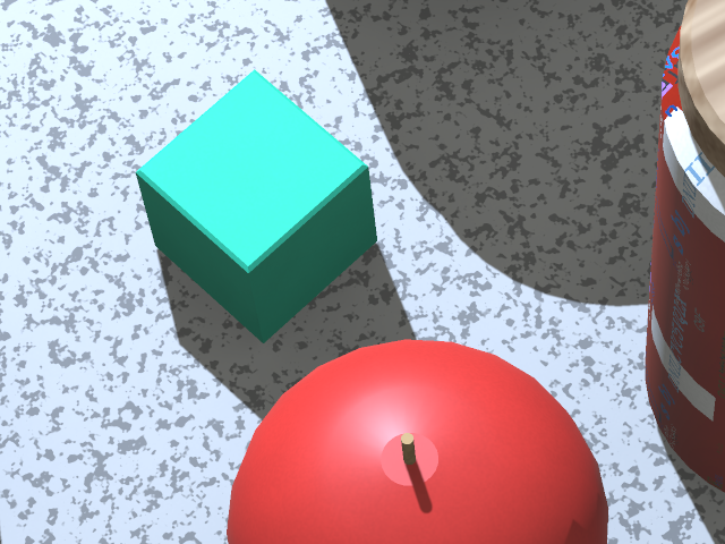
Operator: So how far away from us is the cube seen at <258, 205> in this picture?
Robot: 0.641 m
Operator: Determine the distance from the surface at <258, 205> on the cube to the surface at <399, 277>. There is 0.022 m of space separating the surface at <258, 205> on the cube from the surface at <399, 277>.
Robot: 0.022 m
